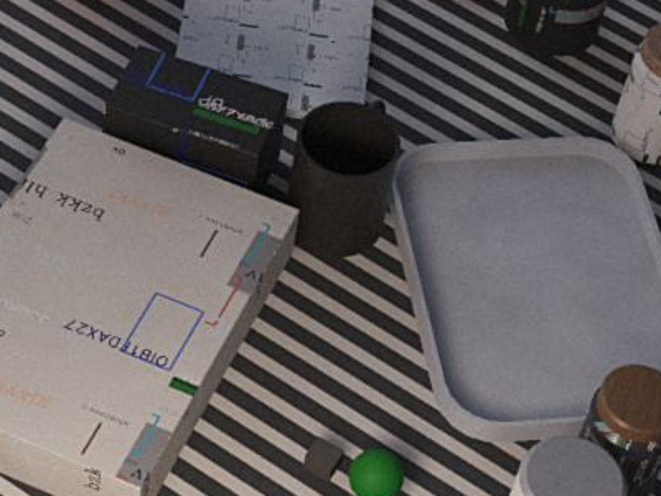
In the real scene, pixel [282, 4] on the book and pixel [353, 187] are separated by 1 foot, point to point.
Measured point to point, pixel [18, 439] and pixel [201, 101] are 1 foot apart.
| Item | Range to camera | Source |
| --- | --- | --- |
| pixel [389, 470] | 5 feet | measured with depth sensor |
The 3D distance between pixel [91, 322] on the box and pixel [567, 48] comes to 2 feet.
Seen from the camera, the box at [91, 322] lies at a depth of 5 feet.
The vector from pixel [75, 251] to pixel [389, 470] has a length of 1 foot.
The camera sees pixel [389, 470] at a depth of 5 feet.
